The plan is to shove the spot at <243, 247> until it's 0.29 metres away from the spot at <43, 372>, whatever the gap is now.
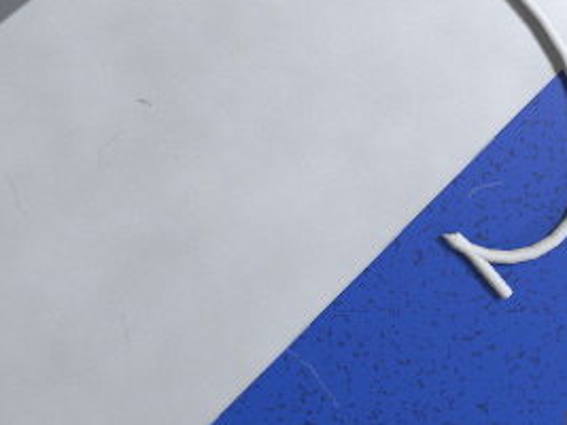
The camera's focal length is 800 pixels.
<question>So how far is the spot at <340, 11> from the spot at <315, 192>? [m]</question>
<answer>~0.05 metres</answer>
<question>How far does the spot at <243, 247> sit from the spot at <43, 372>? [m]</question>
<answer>~0.07 metres</answer>
